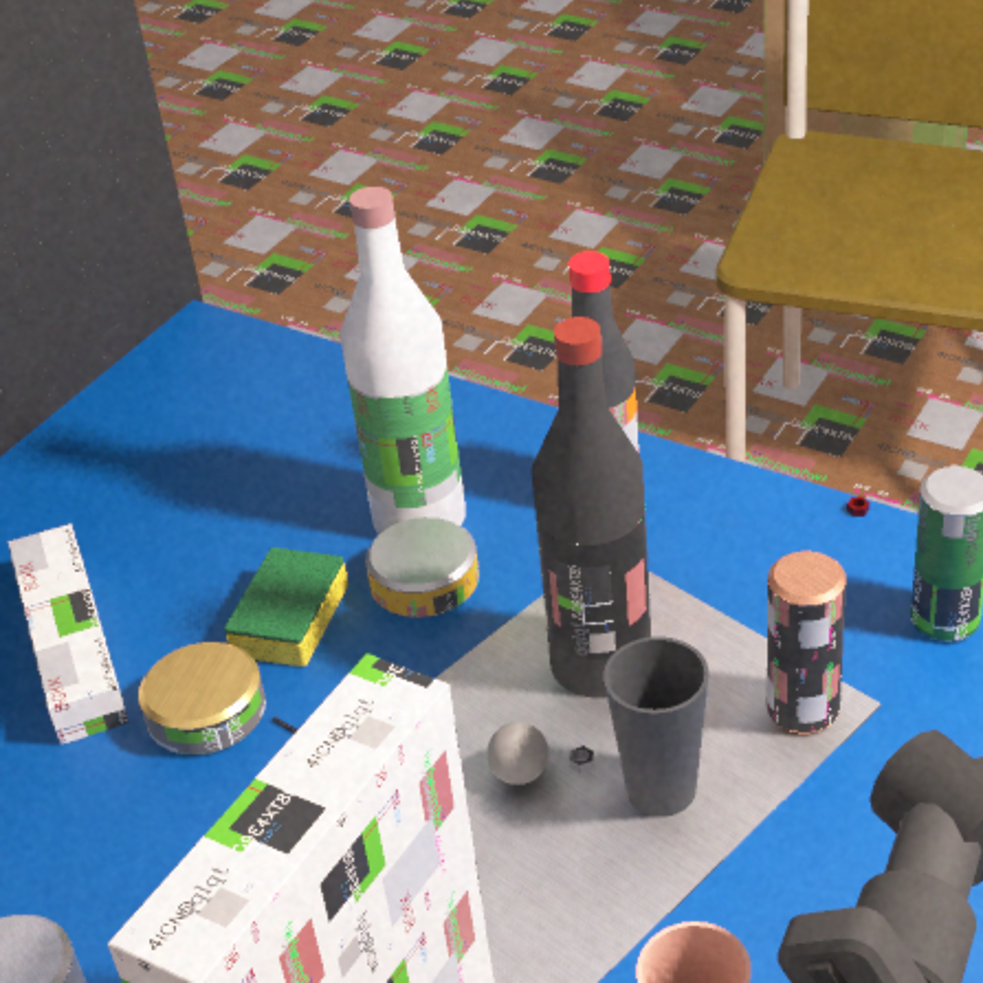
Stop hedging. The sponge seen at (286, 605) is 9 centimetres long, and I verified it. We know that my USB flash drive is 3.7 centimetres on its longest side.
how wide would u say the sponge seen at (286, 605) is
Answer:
Approx. 6 centimetres.
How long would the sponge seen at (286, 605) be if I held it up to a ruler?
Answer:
9 centimetres.
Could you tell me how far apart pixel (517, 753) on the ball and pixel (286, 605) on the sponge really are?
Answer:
Approx. 23 centimetres.
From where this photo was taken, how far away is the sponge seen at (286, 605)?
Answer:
Approx. 130 centimetres.
